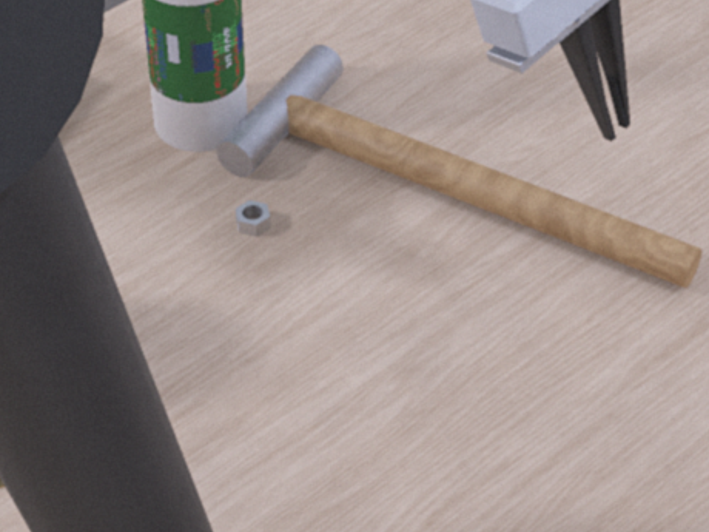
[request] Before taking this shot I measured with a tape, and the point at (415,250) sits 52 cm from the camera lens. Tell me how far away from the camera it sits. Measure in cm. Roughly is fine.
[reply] 52 cm
